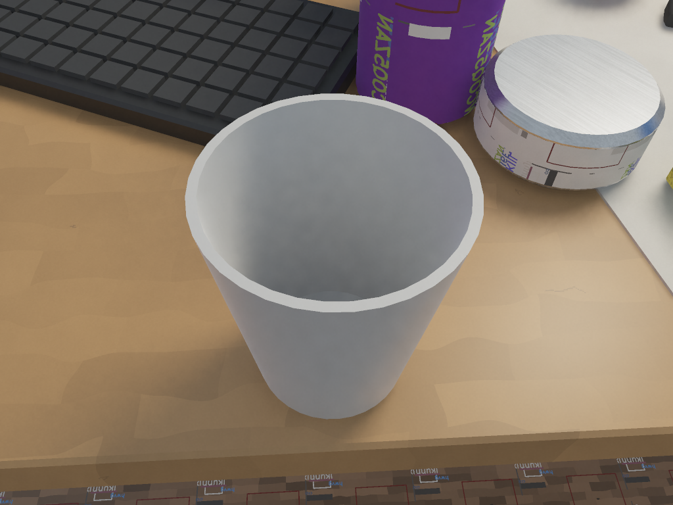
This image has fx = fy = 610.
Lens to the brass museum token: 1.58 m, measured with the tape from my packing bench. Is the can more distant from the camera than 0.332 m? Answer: No
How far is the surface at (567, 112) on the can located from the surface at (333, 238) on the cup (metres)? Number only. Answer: 0.128
